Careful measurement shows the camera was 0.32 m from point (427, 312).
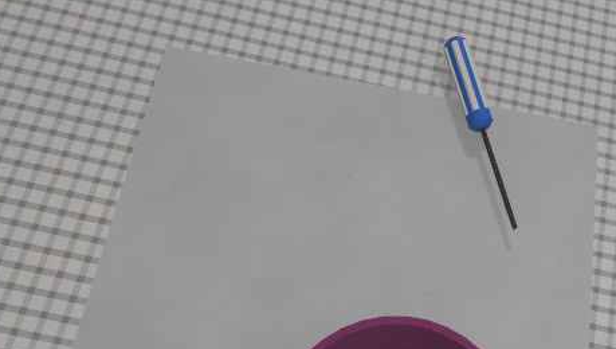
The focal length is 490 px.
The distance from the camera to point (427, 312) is 0.32 m.
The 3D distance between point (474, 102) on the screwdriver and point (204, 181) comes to 0.2 m.
